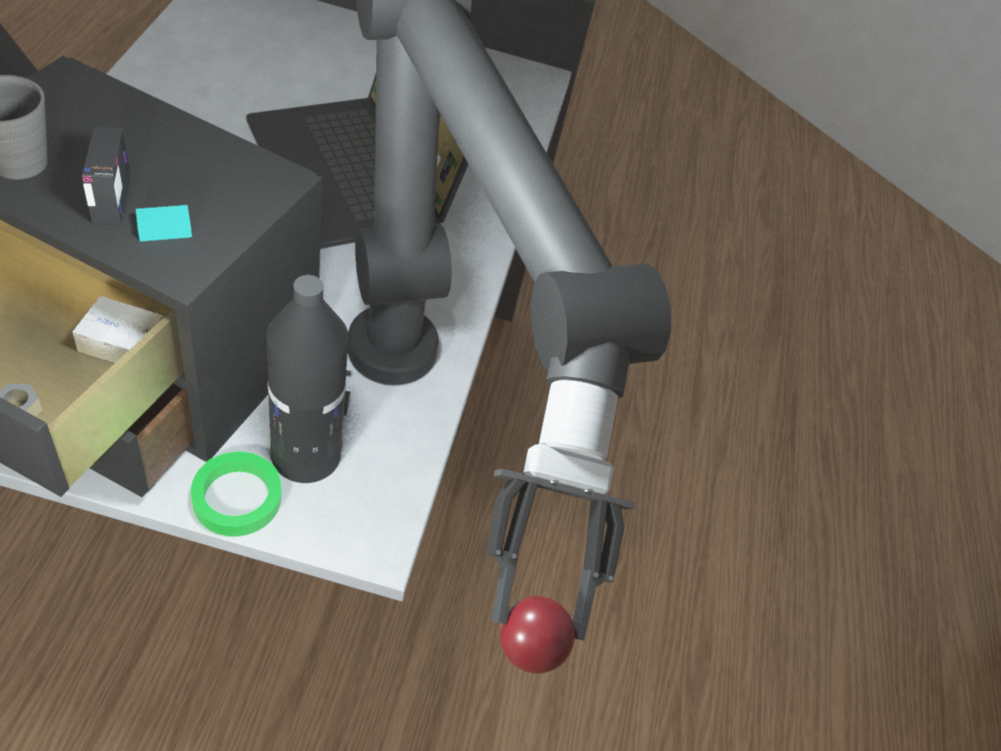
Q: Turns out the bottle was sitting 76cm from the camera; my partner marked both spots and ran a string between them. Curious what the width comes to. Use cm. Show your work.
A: Depth = 76.0 cm (your figure)
Endpoints: (268, 379), (345, 379)
Size in the image = 345 - 268 = 77 px
Focal length ~ 960 px
Physical size = depth * size in the image / focal length = 76.0 * 77 / 960 = 6.1 cm
